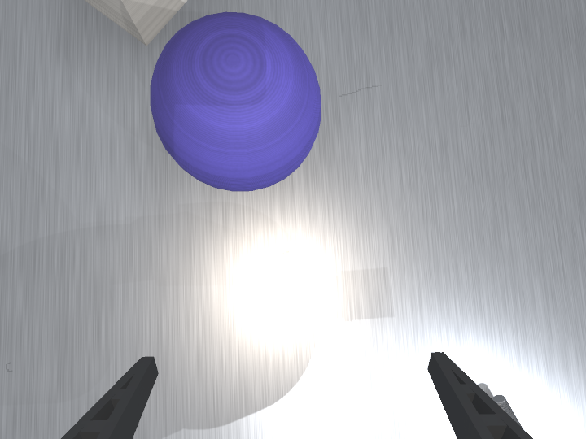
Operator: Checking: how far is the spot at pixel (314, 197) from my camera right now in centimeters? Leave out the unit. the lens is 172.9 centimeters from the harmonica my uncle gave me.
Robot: 16
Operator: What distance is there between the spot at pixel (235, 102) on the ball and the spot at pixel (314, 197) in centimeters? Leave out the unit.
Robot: 7.6
